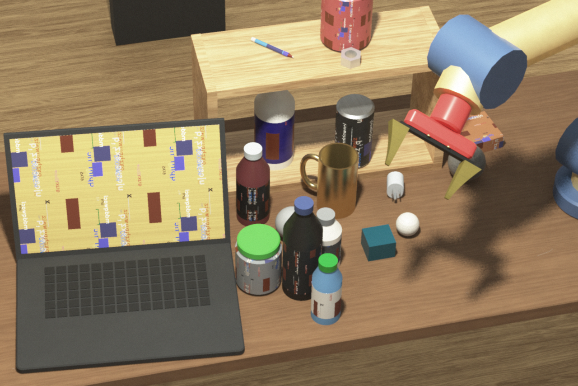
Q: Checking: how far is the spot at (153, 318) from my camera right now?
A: 2.43m
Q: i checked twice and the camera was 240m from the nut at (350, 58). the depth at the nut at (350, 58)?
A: 240m can't be right. It looks like about 2.51m.
